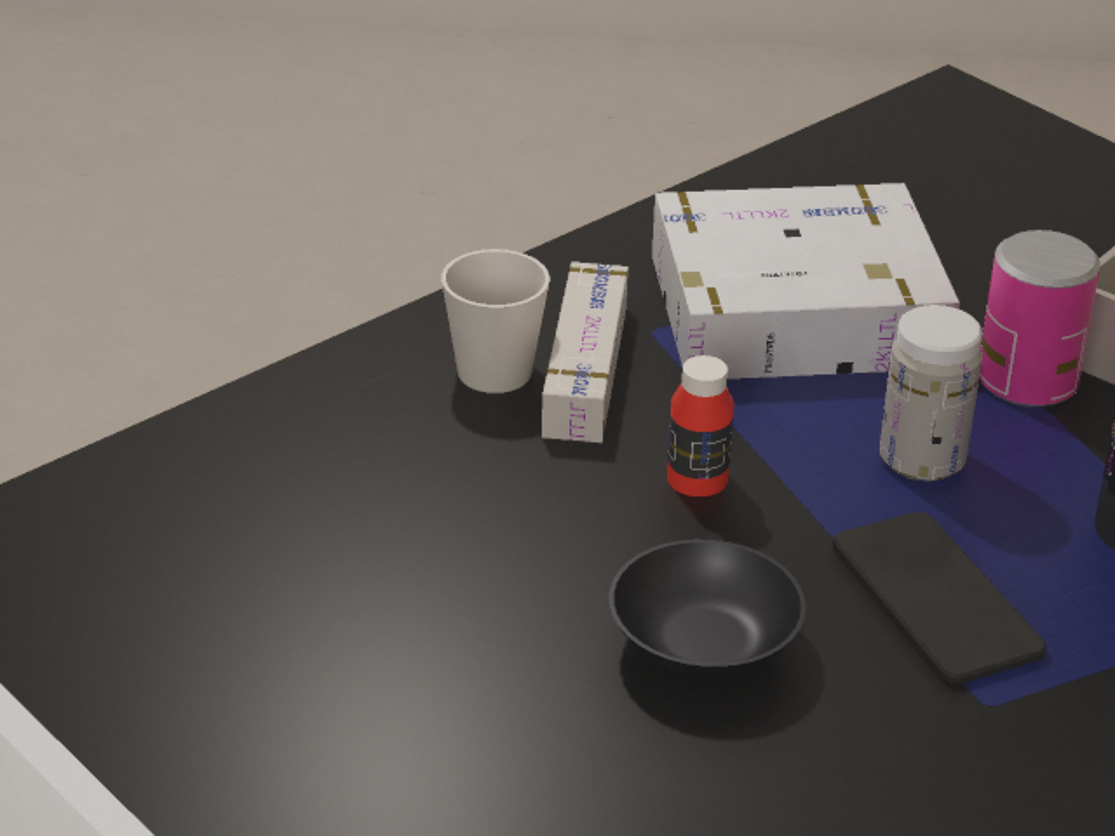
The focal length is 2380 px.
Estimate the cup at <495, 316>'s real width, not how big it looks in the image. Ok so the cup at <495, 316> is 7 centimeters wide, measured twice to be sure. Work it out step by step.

Physical size ≈ 7.0 cm (given)
Answer: 7.0 cm
